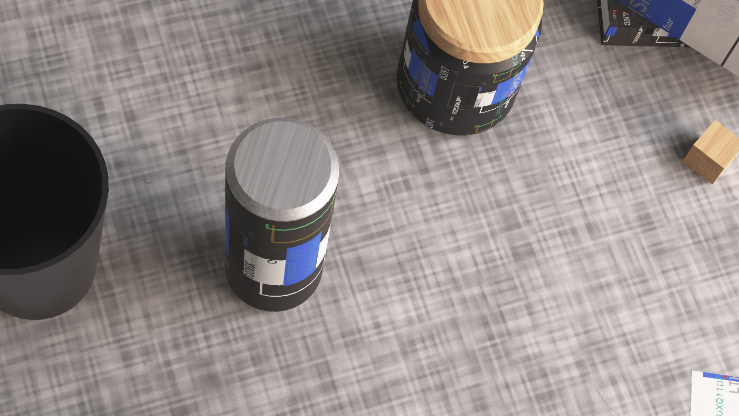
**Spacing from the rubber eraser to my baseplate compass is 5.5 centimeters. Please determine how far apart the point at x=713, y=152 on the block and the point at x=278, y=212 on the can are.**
28.7 centimeters.

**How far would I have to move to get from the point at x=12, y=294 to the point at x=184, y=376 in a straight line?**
10.5 centimeters.

